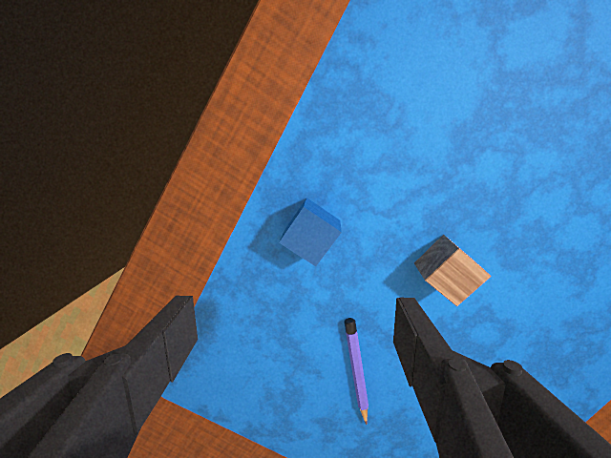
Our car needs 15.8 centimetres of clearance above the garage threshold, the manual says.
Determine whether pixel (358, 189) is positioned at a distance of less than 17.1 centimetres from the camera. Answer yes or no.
No.
